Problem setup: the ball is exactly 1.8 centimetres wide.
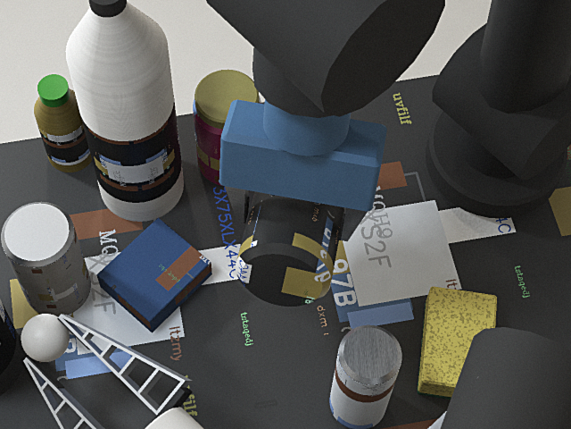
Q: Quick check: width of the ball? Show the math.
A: Actual size = 1.8 cm (your figure)
There's nothing to calculate: the width is 1.8 cm.
